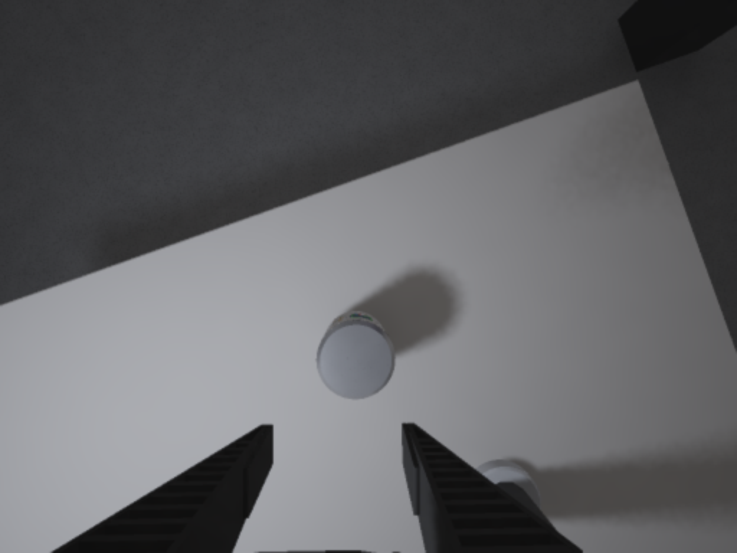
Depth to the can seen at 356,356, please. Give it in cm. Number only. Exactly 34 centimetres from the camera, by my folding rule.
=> 34
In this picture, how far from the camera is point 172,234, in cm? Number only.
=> 119.5
